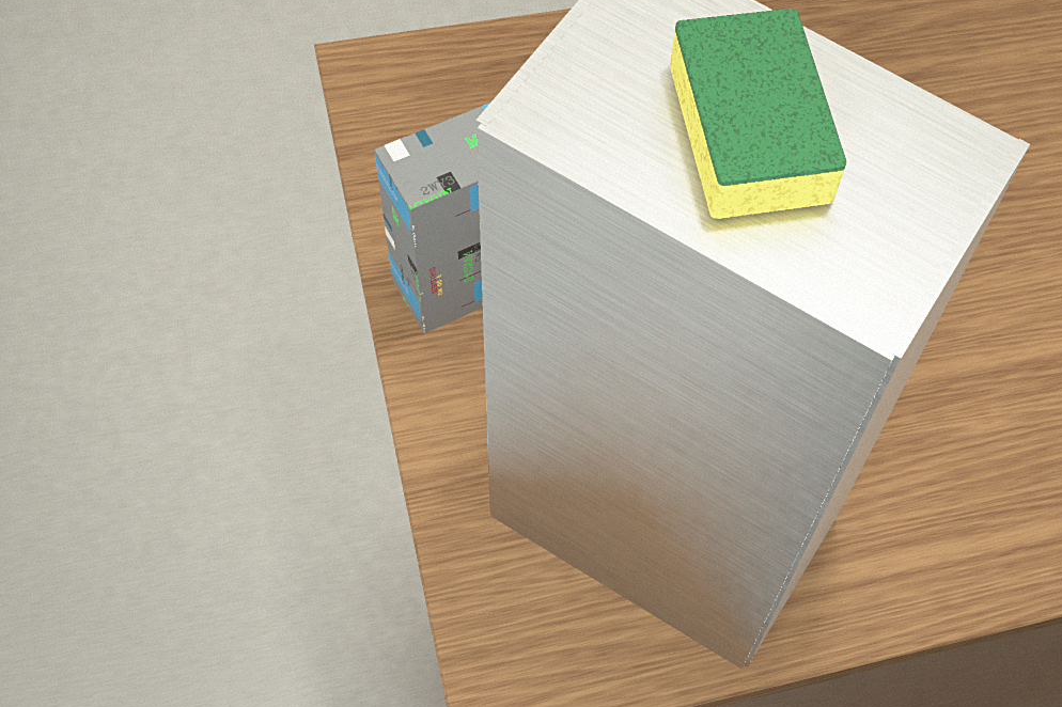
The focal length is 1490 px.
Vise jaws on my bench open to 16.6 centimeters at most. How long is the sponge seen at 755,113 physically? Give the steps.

Distance from the camera ≈ 80.2 cm
Edge pixels: (731, 15), (784, 209)
Size in pixels = √((784 - 731)² + (209 - 15)²) = 201 px
Physical size = distance from the camera · size in pixels / focal length = 80.2 · 201 / 1490 = 10.8 cm
